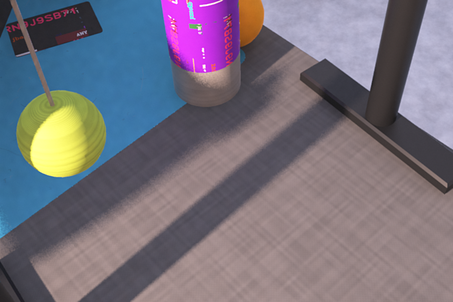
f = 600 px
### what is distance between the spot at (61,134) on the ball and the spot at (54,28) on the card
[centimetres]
36.6cm.

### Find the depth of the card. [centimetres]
59.2cm.

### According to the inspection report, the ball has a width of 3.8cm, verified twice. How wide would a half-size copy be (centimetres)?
1.9cm.

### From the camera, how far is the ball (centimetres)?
25.4cm.

